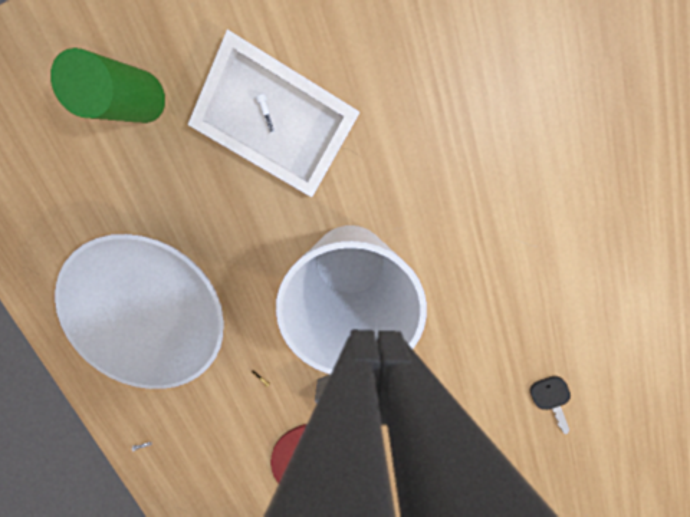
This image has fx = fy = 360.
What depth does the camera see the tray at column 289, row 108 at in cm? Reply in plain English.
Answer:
Around 22.9 cm.
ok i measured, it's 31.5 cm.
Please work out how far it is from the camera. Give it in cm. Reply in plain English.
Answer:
Depth: 31.5 cm.
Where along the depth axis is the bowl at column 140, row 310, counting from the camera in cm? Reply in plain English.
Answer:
The depth is 37.8 cm.
